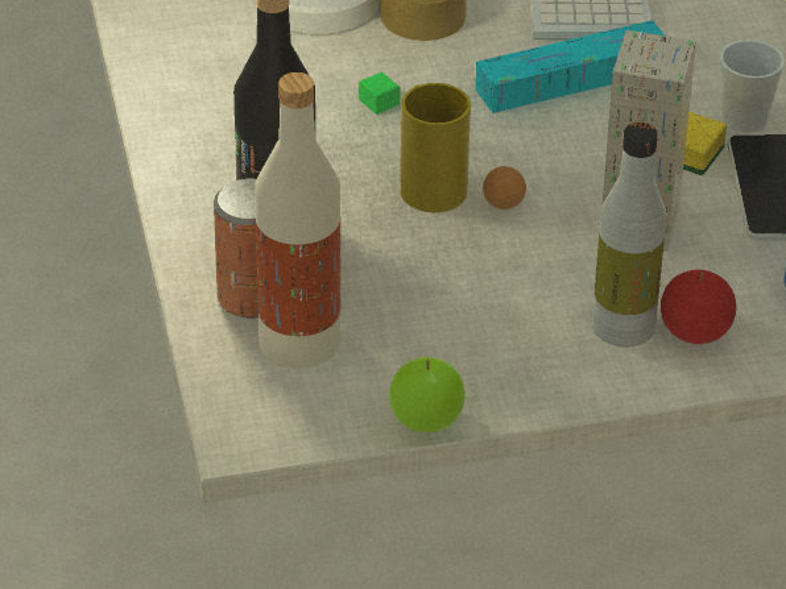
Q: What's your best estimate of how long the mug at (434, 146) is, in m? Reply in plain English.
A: The overall length of the mug at (434, 146) works out to 0.13 m.
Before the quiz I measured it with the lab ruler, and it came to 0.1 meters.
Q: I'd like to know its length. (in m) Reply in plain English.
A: The longest visible dimension of the mug at (434, 146) is 0.1 m.
